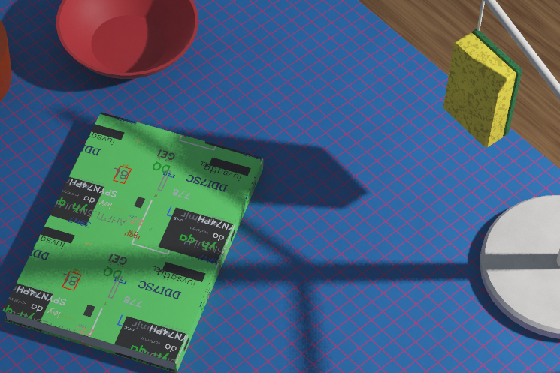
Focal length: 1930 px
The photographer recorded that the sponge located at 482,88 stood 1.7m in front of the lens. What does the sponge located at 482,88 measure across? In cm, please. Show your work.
Depth = 170.0 cm (your figure)
Edges: (447, 80), (516, 95)
Apparent span = sqrt((516 - 447)**2 + (95 - 80)**2) = 71 px
True span = depth * apparent span / focal length = 170.0 * 71 / 1930 = 6.3 cm
